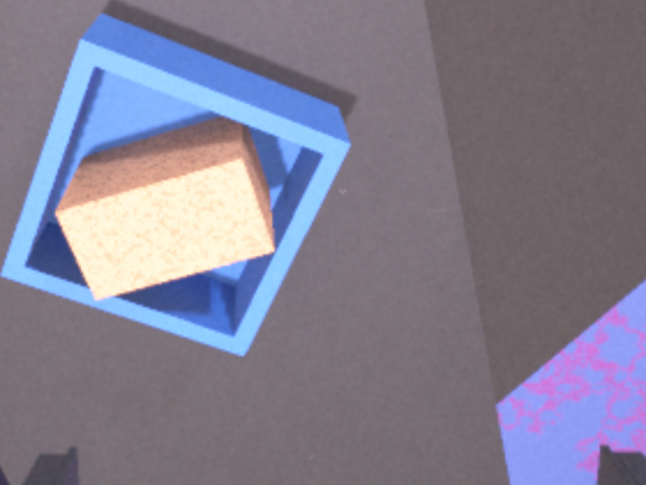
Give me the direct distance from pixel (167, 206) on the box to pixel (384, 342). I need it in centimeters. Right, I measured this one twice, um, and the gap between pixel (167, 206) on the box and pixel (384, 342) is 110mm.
11 cm

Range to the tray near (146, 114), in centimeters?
Approx. 21.7 cm

